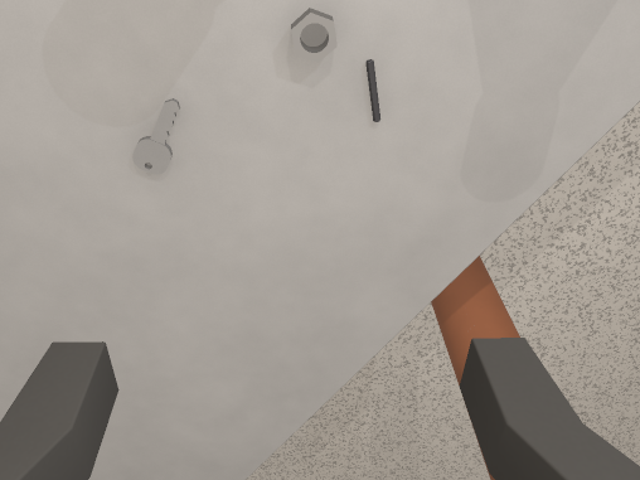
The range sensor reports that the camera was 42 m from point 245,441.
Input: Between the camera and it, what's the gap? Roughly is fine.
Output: That 42 m doesn't fit this picture. I'd estimate 42 cm.
